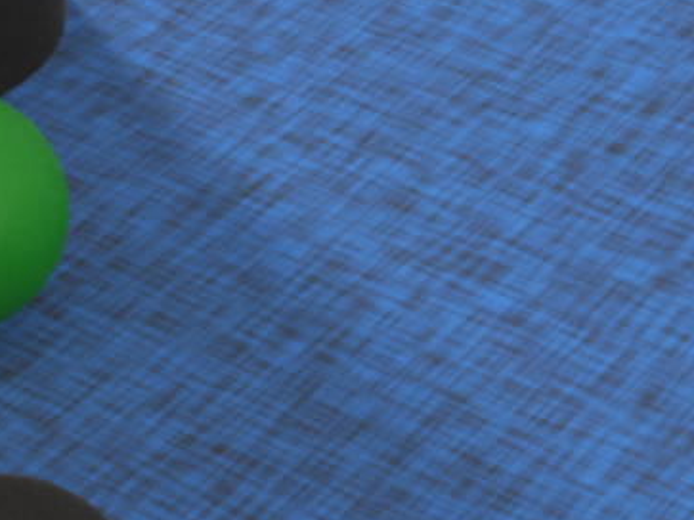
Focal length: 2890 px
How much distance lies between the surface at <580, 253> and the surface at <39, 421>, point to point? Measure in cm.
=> 9.9
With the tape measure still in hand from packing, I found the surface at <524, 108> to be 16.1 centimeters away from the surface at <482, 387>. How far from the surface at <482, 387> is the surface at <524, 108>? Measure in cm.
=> 16.1
